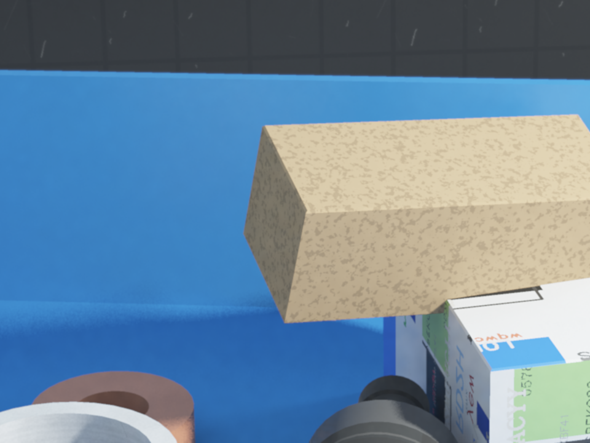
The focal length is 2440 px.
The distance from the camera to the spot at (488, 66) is 1569 millimeters.
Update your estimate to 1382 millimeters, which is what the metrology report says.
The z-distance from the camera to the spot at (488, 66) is 1382 millimeters.
